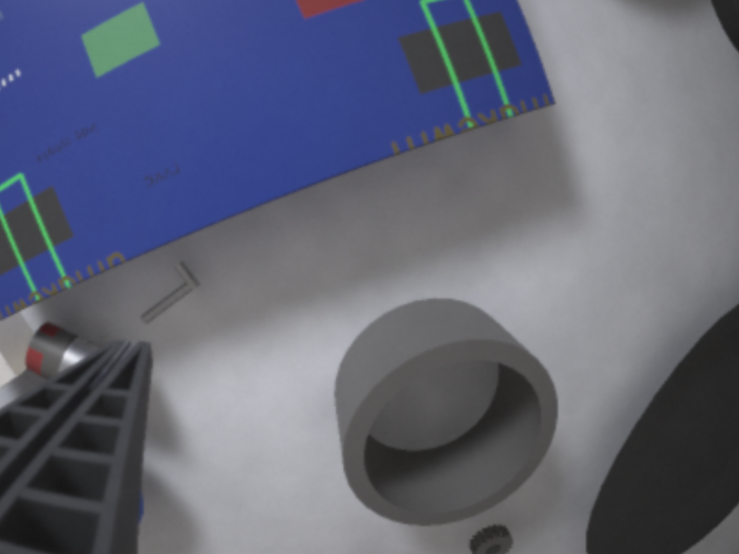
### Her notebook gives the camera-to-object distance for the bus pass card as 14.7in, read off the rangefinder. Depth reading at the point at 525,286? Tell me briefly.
Somewhere near 8.2in.

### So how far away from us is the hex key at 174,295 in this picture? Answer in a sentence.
It's about 7.1in away.

